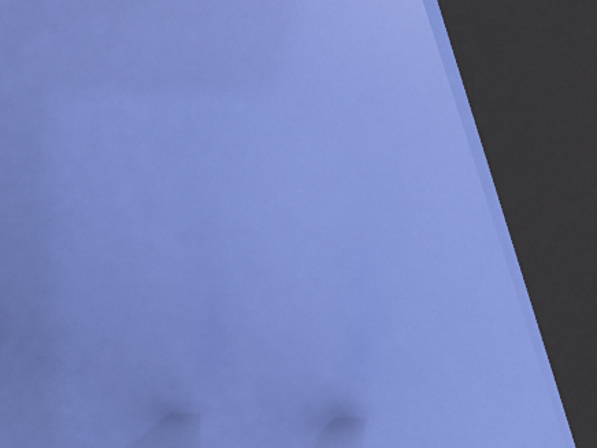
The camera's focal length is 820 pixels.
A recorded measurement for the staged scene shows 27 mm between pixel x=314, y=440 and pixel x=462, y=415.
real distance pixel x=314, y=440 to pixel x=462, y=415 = 27 mm
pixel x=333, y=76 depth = 111 mm
